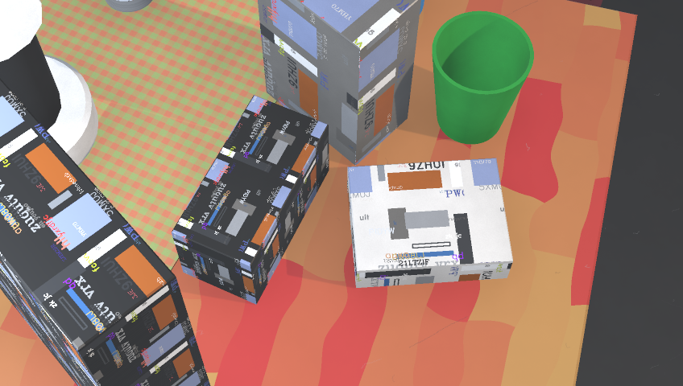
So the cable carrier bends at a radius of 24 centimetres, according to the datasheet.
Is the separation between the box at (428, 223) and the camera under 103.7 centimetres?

Yes.

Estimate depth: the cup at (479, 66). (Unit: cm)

86.2 centimetres.

